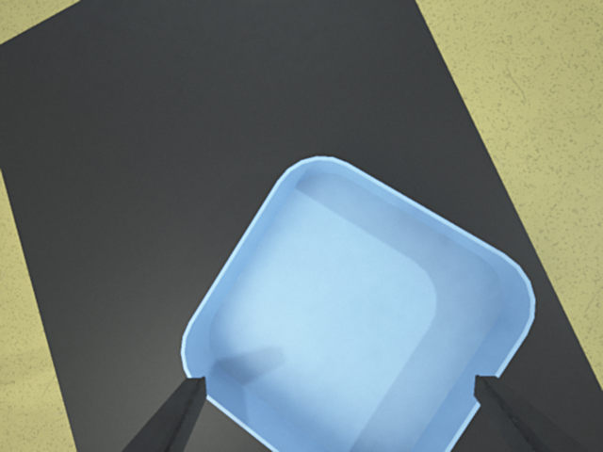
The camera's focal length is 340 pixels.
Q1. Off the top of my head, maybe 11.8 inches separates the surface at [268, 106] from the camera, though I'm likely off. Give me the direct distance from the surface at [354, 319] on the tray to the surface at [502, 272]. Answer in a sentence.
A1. The distance is about 3.5 inches.

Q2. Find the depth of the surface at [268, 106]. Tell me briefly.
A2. Approximately 9.3 inches.

